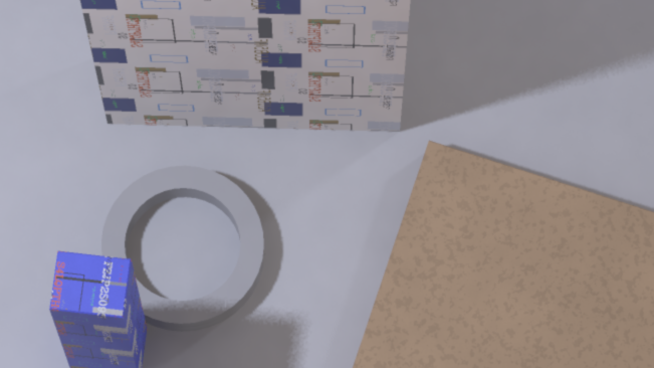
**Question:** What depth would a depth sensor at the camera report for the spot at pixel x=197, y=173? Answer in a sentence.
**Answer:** Measured from the camera, the spot at pixel x=197, y=173 is 2.25 m away.

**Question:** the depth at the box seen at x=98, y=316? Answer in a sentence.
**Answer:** The box seen at x=98, y=316 has a depth from the camera of 2.05 m.

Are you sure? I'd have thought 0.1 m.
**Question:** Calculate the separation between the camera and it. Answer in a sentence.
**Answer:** In camera coordinates, the box seen at x=98, y=316 has a depth of 2.05 m.

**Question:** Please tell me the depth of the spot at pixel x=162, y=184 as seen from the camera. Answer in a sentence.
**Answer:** Seen from the camera, the spot at pixel x=162, y=184 lies at a depth of 2.25 m.

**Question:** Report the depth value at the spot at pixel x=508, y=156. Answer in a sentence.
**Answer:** Along the camera's viewing axis, the spot at pixel x=508, y=156 is 2.28 m out.

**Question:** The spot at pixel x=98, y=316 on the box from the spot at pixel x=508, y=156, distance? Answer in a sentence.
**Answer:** Measured in 3D, the distance from the spot at pixel x=98, y=316 on the box to the spot at pixel x=508, y=156 is 0.36 m.

